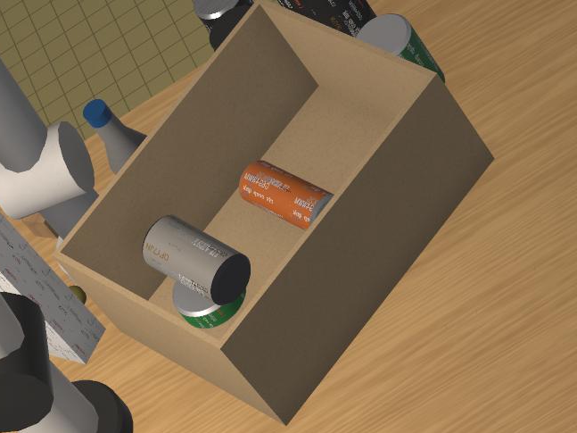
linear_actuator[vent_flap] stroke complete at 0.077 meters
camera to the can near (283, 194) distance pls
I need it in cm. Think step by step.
Actual span: about 5.2 cm
Opposite edges: (273, 213), (293, 174)
Span in pixels = sqrt((293 - 273)^2 + (213 - 174)^2) = 44 px
Focal length: about 2970 px
Distance from the camera = focal length * actual span / span in pixels = 2970 * 5.2 / 44 = 351.0 cm
